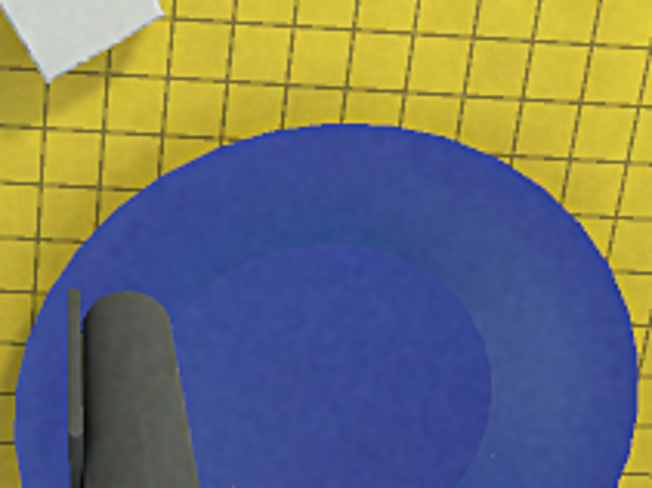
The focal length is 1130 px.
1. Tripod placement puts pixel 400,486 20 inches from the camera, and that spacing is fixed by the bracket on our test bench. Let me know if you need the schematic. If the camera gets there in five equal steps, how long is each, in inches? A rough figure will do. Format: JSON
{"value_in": 4}
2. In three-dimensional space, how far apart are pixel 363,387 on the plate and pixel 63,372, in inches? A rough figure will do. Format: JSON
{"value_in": 5}
